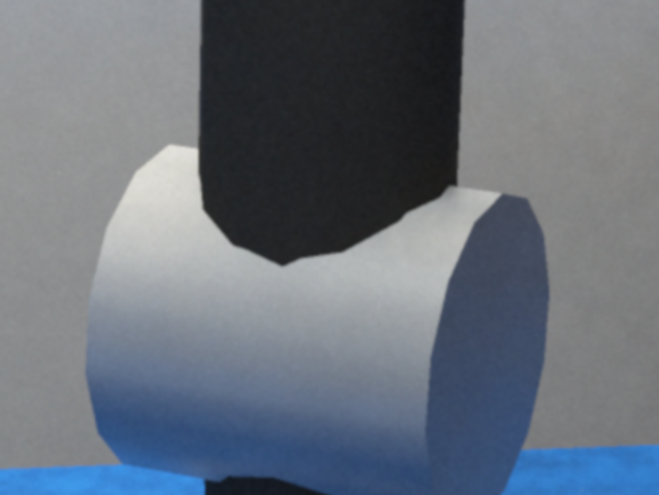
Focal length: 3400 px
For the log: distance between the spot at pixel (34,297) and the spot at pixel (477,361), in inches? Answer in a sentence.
Going straight from the spot at pixel (34,297) to the spot at pixel (477,361) covers 21.1 inches.

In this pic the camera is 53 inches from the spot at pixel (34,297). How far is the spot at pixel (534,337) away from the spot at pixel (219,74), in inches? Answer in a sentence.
Between the spot at pixel (534,337) and the spot at pixel (219,74), the distance is 4.4 inches.

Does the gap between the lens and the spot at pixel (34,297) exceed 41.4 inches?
yes

